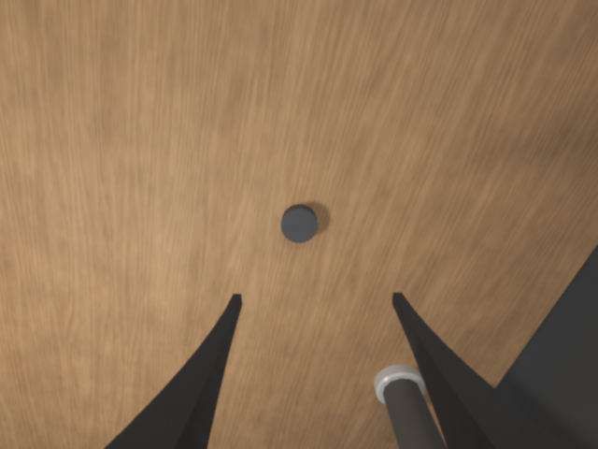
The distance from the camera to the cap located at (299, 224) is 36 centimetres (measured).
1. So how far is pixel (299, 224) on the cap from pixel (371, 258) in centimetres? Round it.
13 centimetres.
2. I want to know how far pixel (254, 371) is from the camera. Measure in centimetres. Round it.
49 centimetres.
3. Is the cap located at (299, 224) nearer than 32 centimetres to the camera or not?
Nope.
